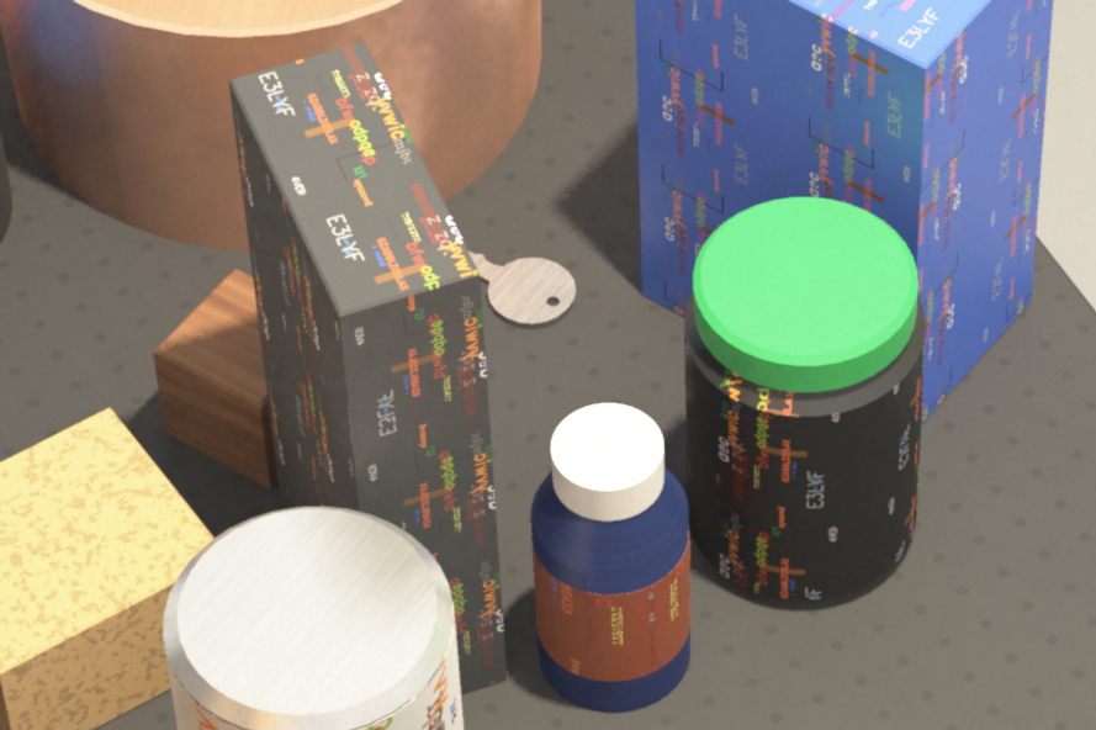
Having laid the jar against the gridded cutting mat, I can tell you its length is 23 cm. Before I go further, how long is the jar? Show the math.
True size = 23.0 cm (your figure)
So the length is 23.0 cm.
